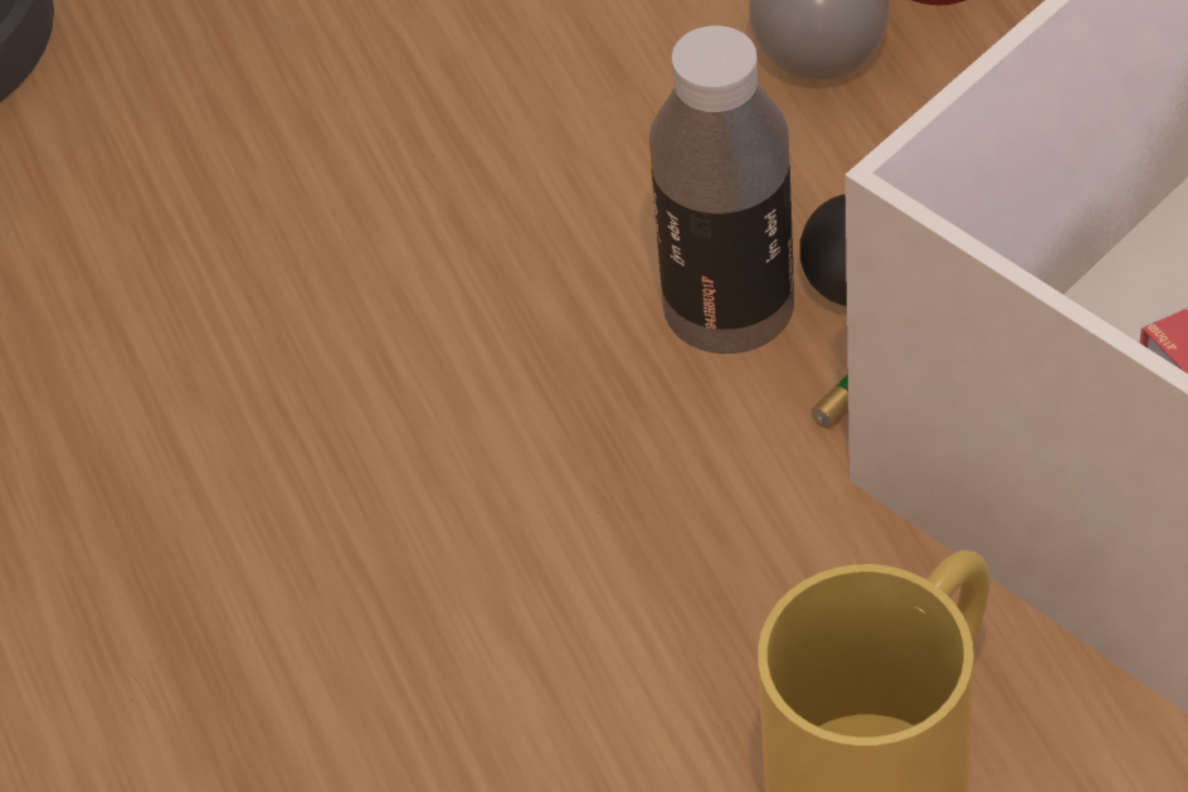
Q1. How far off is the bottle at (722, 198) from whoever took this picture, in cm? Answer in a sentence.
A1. It's roughly 117.4 cm from the lens.

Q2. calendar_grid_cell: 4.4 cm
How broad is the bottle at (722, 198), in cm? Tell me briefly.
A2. Around 4.9 cm, I'd say.

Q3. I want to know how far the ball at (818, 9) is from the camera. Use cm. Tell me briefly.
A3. 129.2 cm from the camera.

